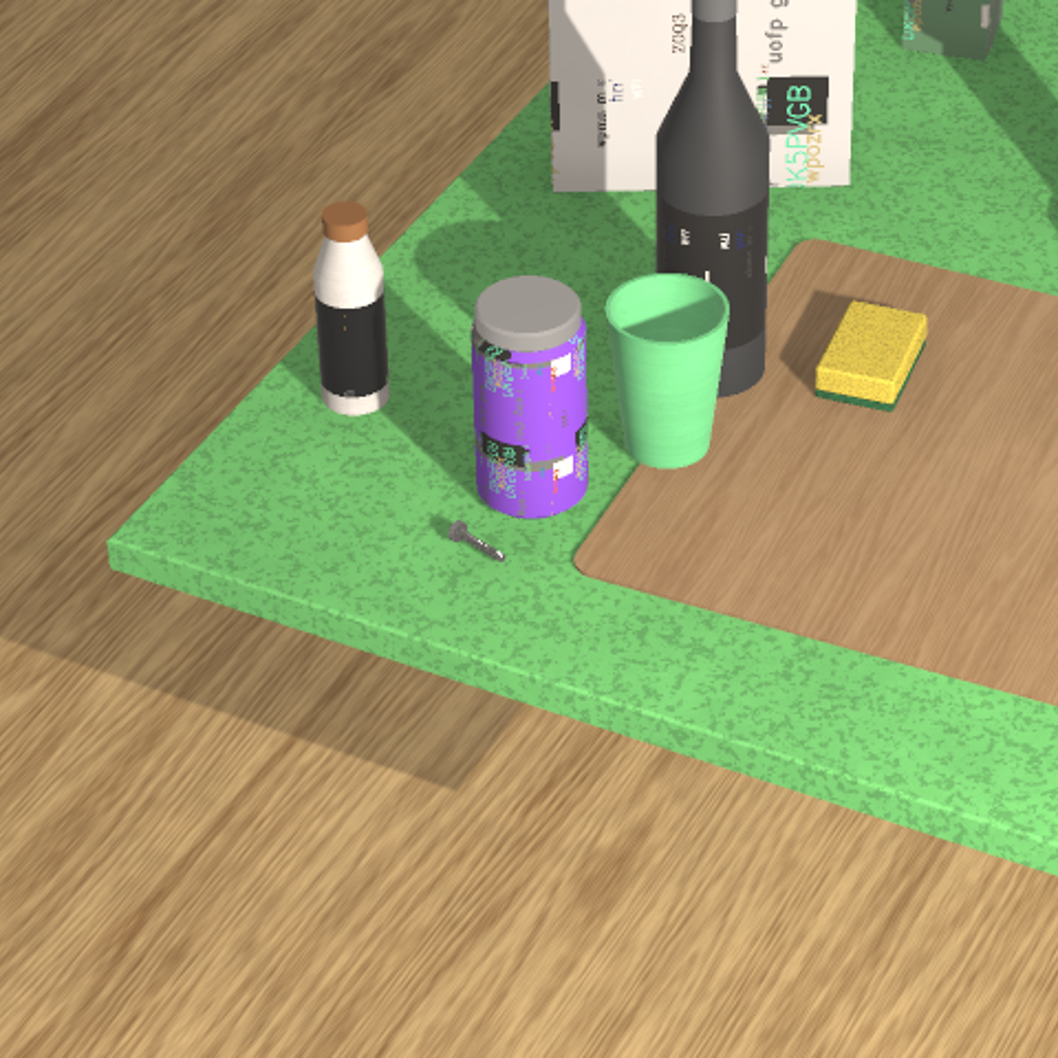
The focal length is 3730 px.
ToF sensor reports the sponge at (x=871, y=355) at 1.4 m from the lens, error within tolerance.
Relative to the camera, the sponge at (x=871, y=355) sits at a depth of 1.4 m.
